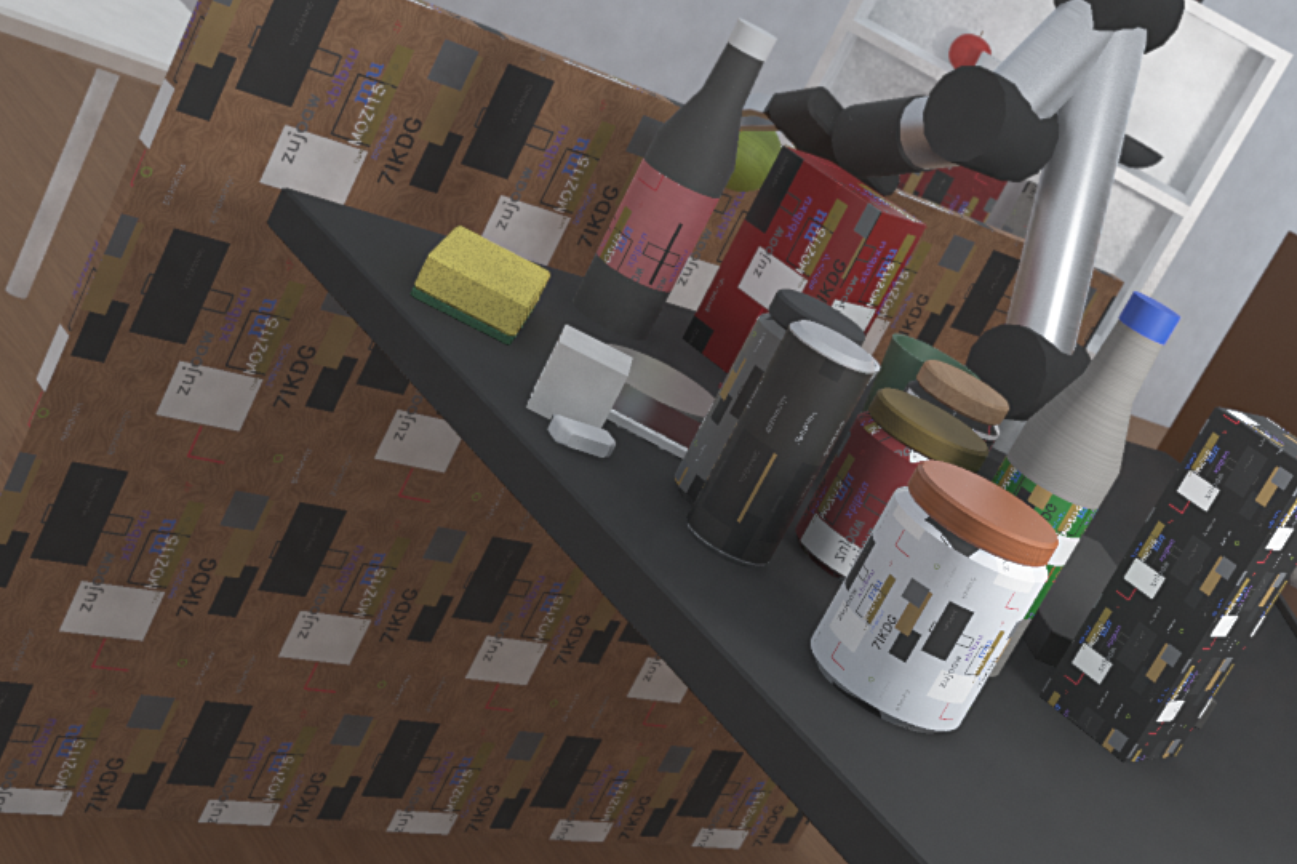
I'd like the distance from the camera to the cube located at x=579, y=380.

Roughly 122.2 centimetres from the viewpoint.

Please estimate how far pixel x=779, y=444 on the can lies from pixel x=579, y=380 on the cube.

That's roughly 15.1 centimetres.

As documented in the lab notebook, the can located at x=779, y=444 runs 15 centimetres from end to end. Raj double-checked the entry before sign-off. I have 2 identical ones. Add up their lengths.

That comes to 30 centimetres.

